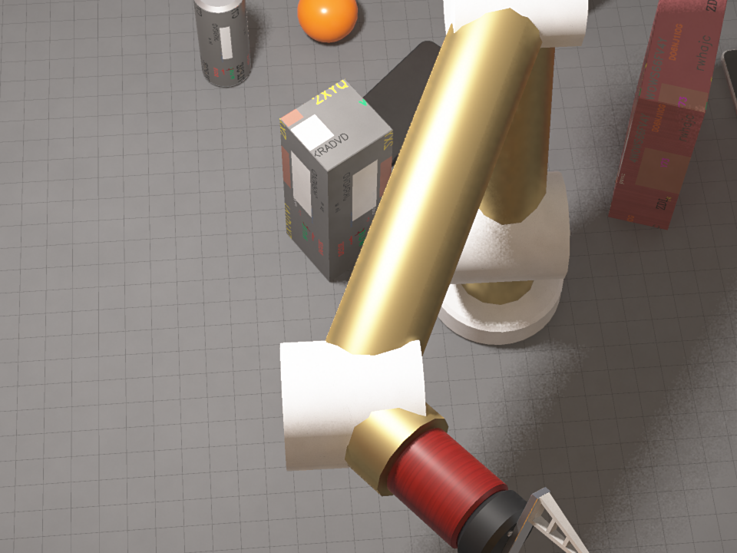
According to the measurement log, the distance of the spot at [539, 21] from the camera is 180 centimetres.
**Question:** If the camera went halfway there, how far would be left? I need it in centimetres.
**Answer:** 90

